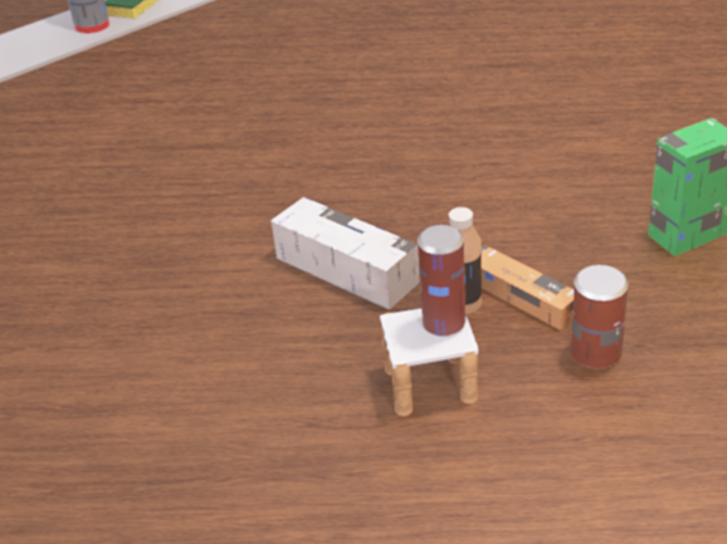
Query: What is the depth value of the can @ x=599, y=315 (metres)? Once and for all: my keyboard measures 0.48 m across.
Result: roughly 1.3 m
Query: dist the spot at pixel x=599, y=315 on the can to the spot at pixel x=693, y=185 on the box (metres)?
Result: roughly 0.29 m
